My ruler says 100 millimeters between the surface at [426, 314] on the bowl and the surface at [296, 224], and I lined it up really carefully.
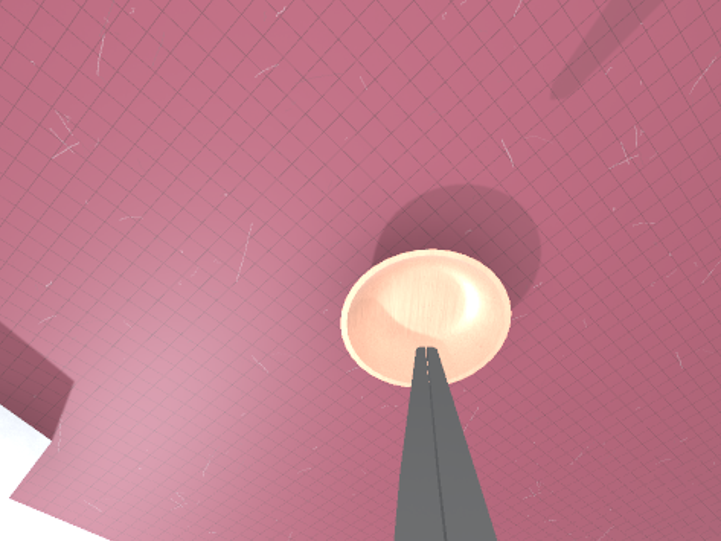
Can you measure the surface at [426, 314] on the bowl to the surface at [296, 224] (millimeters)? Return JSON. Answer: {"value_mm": 100}
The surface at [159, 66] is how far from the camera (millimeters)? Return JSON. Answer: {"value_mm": 218}
